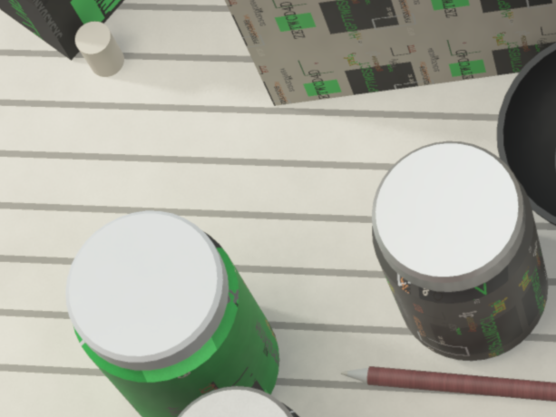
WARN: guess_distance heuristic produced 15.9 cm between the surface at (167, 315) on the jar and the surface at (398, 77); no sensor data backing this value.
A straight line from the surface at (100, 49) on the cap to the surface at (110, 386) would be 16.3 cm long.
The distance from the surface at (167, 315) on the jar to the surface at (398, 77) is 19.9 cm.
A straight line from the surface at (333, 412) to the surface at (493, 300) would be 11.2 cm long.
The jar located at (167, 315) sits 90 cm from the camera.
